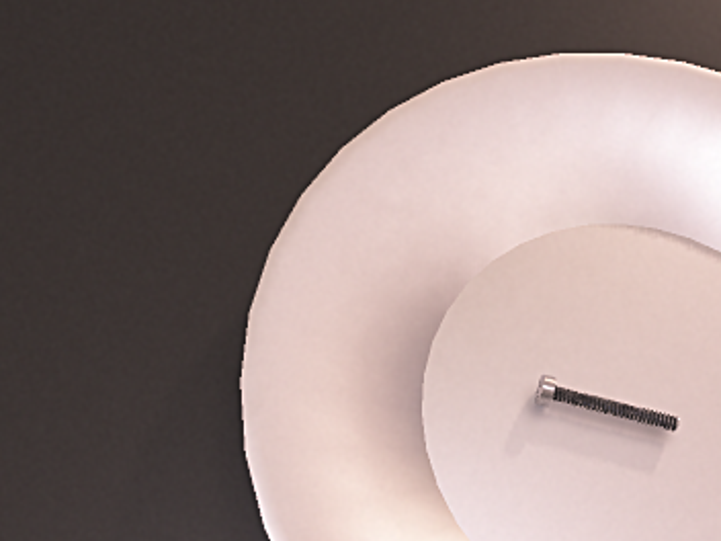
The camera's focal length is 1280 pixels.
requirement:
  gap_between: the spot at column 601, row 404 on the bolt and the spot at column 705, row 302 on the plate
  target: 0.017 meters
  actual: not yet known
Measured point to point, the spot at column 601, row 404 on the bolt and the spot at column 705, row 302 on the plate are 0.034 meters apart.
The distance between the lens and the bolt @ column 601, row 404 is 0.231 meters.
